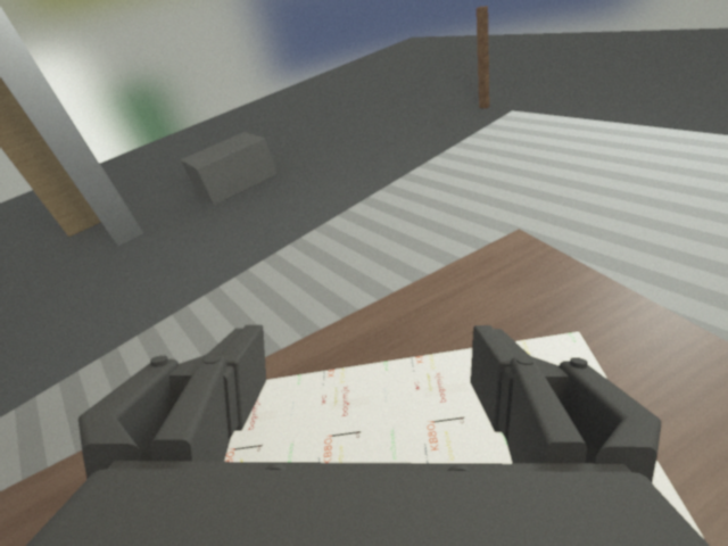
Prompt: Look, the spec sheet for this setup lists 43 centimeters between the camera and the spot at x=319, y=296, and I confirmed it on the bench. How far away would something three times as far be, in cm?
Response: 129

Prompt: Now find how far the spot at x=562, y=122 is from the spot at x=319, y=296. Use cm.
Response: 49.2

